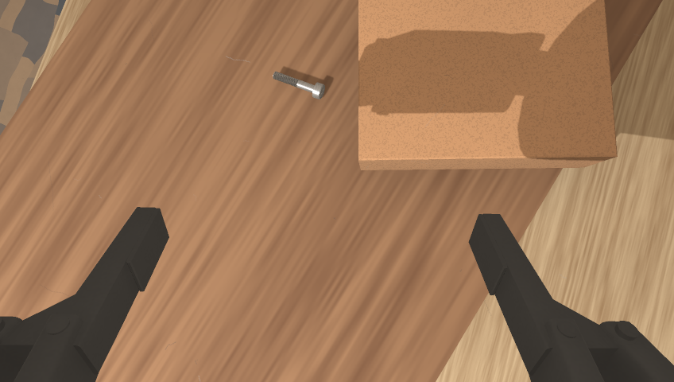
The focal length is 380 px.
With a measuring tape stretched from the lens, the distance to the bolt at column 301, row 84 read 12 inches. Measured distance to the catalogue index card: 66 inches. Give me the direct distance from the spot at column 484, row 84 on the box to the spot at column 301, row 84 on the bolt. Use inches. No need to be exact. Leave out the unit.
5
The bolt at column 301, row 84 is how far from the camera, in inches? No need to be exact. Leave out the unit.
12
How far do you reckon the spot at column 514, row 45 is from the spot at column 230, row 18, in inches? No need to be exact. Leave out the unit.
9
